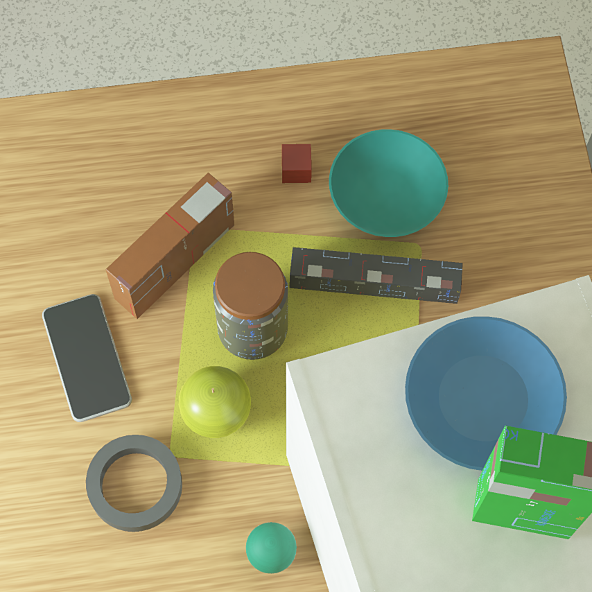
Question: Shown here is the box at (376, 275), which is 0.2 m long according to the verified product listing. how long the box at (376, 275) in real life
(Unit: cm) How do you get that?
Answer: True size ~ 20.0 cm (given)
So the length is 20.0 cm.
